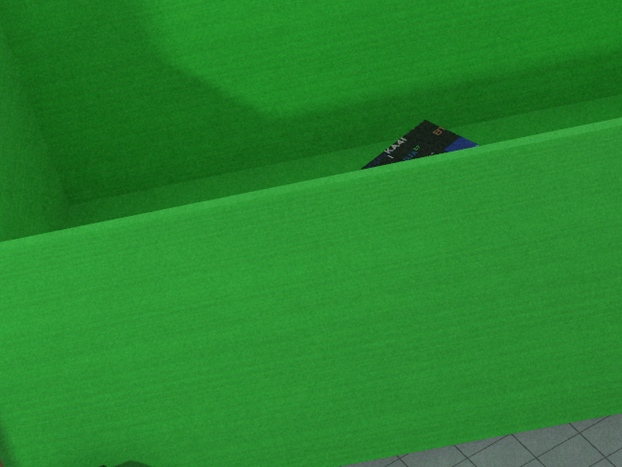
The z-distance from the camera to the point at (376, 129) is 9 feet.
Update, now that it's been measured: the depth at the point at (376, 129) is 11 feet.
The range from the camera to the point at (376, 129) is 11 feet.
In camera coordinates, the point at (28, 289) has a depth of 10 feet.
